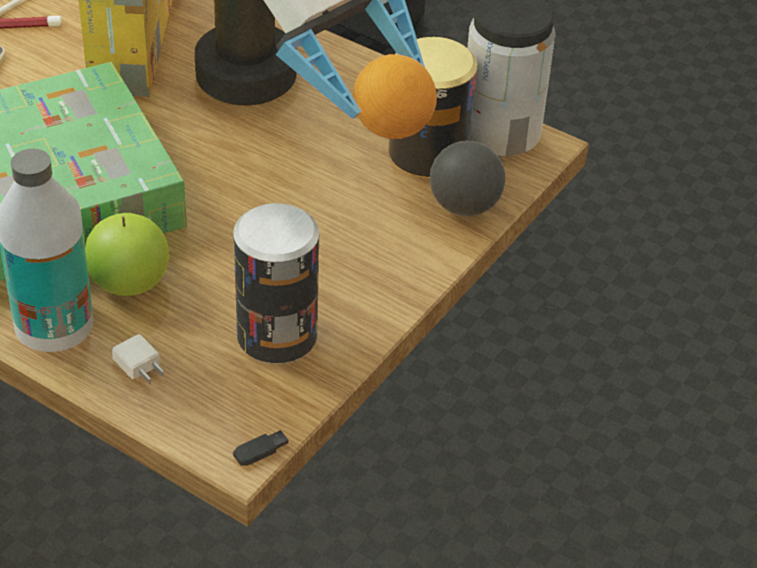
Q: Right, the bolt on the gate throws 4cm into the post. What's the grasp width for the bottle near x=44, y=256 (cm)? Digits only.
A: 6
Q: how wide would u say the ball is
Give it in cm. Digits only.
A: 6
